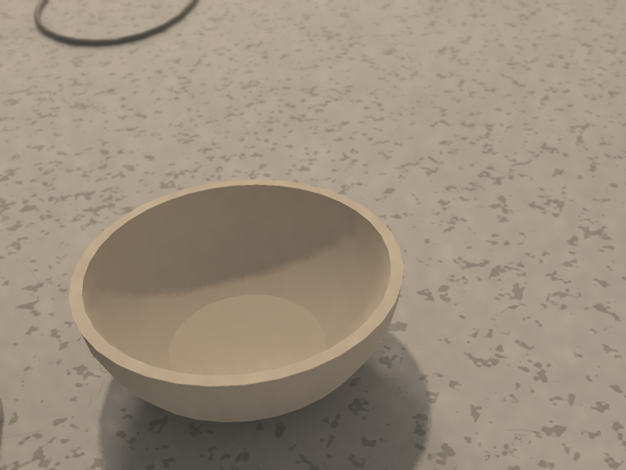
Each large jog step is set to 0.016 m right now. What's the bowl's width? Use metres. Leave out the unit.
0.08

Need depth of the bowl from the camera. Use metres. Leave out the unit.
0.21

